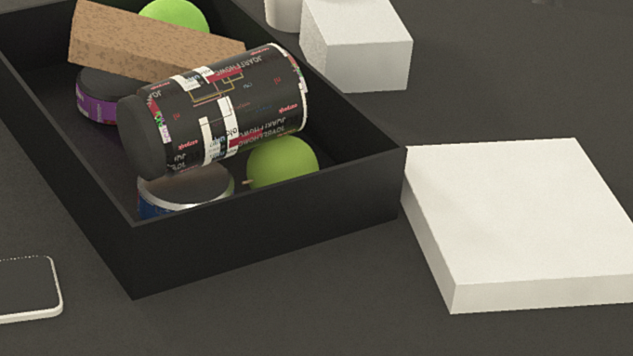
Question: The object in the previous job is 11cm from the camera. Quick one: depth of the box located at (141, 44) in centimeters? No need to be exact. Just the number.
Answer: 115

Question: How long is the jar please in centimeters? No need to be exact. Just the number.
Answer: 16

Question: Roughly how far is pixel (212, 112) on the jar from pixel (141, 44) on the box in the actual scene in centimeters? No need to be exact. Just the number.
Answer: 15

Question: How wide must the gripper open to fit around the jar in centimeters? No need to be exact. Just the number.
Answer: 8

